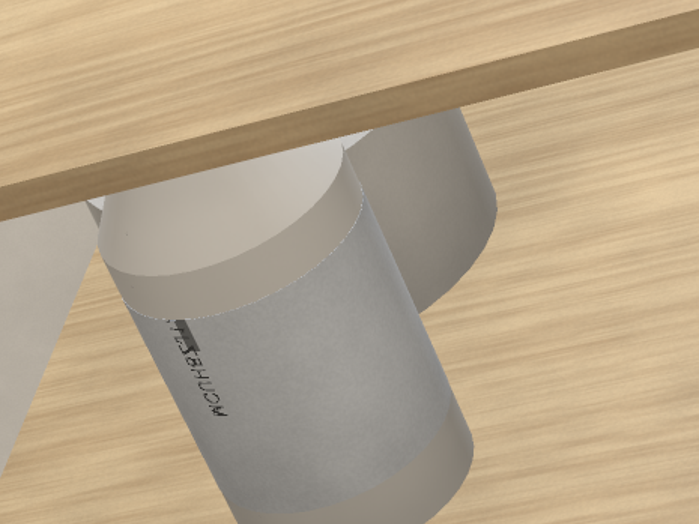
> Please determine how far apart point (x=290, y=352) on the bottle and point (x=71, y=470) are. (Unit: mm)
Straight line: 117 millimetres.
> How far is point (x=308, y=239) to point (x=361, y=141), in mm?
Around 87 millimetres, point to point.
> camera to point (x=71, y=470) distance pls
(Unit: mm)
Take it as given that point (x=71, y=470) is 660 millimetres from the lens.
The depth is 660 millimetres.
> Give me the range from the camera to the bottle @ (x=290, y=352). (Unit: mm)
562 millimetres.
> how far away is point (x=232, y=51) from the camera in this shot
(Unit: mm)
498 millimetres.
